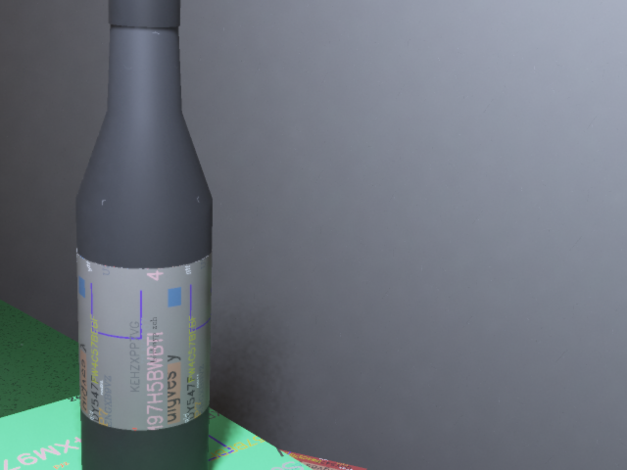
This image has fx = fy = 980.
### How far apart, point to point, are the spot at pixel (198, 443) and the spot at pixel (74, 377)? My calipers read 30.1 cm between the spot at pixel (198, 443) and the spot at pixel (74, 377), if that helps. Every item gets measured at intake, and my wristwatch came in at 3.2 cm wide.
You said it's 30.1 cm.

